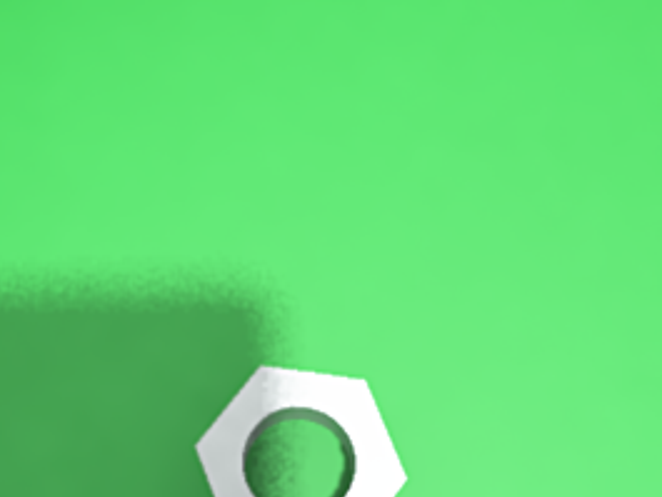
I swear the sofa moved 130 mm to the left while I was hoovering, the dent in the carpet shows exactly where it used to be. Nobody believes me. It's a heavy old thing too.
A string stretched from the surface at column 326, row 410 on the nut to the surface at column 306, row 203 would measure 47 mm.
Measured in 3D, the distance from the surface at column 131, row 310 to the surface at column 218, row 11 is 65 mm.
